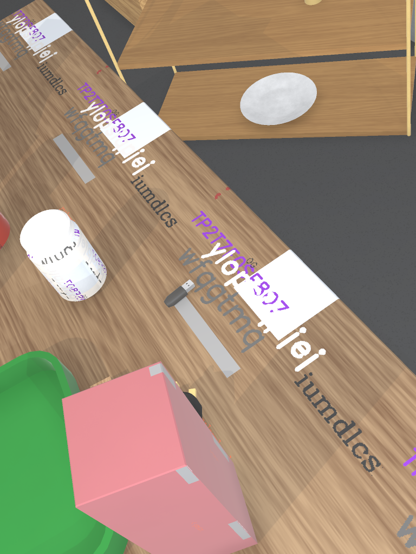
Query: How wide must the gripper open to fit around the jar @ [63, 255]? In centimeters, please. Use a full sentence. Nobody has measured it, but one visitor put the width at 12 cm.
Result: The jar @ [63, 255] measures 6 cm across.
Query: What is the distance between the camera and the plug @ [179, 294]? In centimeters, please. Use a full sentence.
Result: The distance from the camera to the plug @ [179, 294] is 66 cm.
